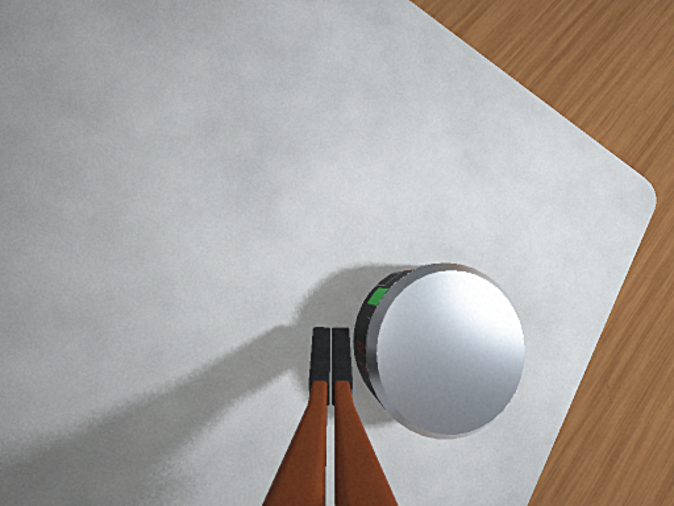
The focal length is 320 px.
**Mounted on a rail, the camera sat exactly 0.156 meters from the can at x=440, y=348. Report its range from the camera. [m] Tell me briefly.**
The stated value is 0.156 meters.

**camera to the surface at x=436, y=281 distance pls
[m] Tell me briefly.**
It's 0.159 meters away.

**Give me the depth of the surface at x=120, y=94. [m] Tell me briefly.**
Depth: 0.174 meters.

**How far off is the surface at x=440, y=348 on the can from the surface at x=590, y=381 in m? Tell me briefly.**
It comes to 0.135 meters.

